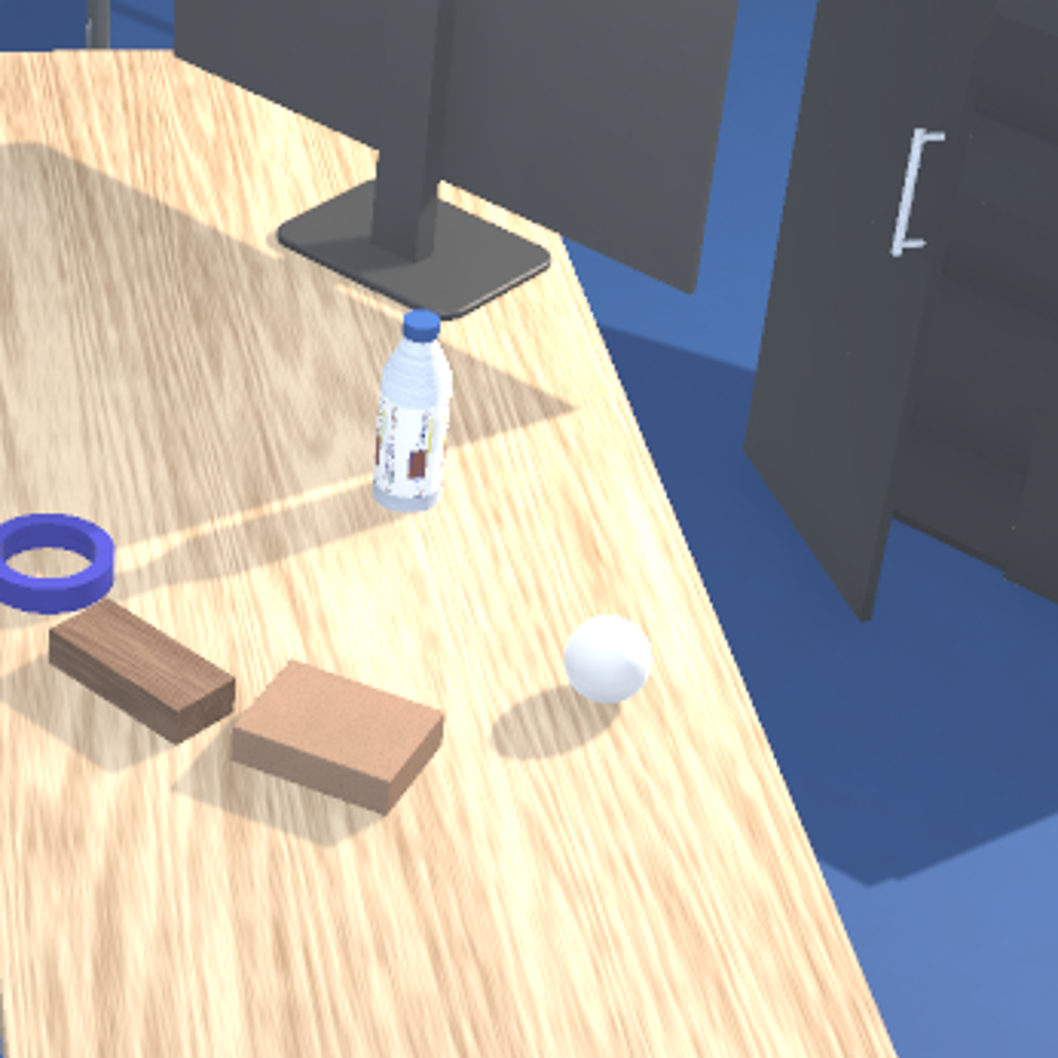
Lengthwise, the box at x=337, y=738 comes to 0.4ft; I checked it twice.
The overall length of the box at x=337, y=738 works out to 0.4ft.
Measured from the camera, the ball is 7ft away.
